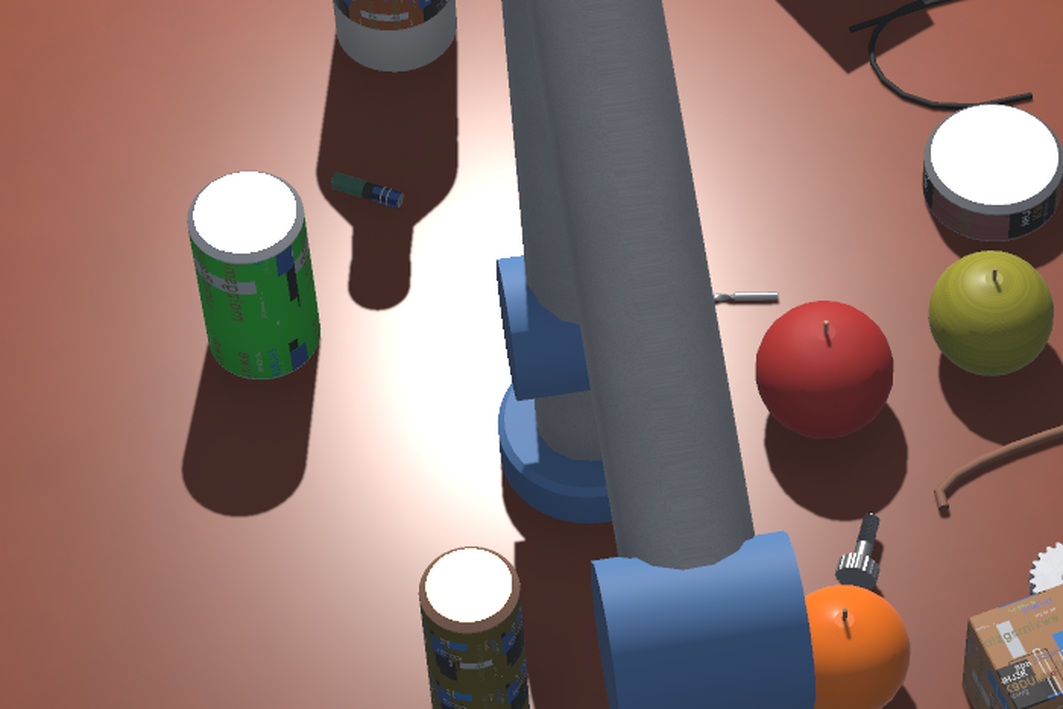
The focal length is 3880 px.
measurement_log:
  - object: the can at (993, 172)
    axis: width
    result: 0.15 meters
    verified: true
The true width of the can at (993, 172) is 0.15 meters.
